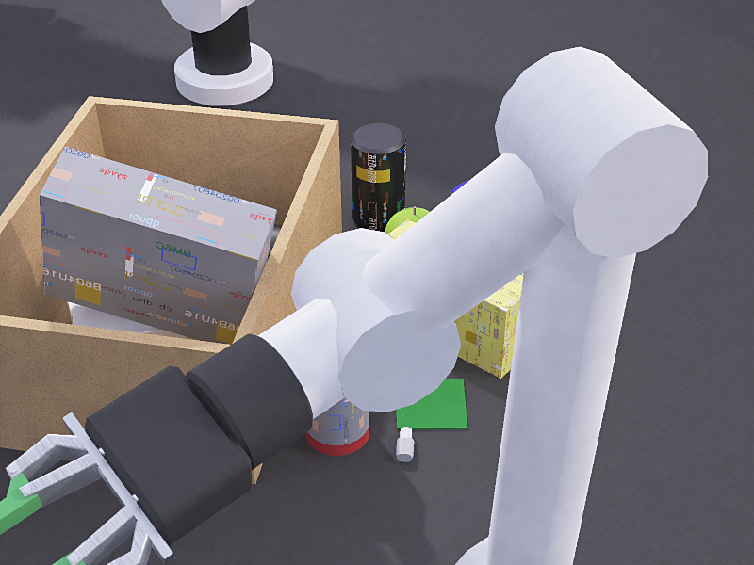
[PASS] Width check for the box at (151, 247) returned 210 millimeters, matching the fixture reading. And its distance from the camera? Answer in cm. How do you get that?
Physical size ≈ 21.0 cm (as stated)
Endpoints: (41, 216), (258, 281)
Size in pixels = sqrt((258 - 41)^2 + (281 - 216)^2) = 227 px
Focal length ≈ 1190 px
Distance from the camera = focal length * physical size / size in pixels = 1190 * 21.0 / 227 = 110.1 cm
